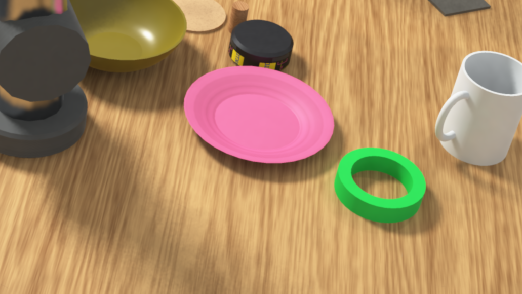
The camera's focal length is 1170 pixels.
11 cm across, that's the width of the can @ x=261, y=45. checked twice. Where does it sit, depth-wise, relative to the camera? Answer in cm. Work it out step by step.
Actual size = 11.0 cm, as given
Endpoints: (230, 40), (292, 48)
Size in the image = √((292 − 230)² + (48 − 40)²) = 63 px
Distance = focal length × actual size ÷ size in the image = 1170 × 11.0 ÷ 63 = 204.3 cm
